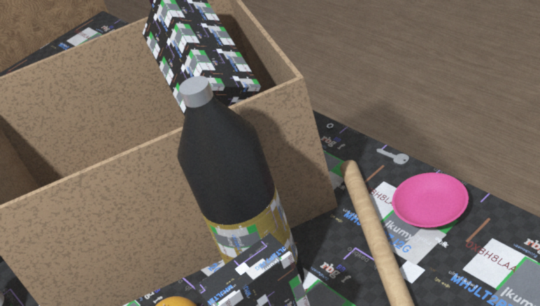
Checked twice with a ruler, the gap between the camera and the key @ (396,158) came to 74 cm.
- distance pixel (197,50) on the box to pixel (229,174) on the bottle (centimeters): 16.8
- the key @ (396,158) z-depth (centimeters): 74
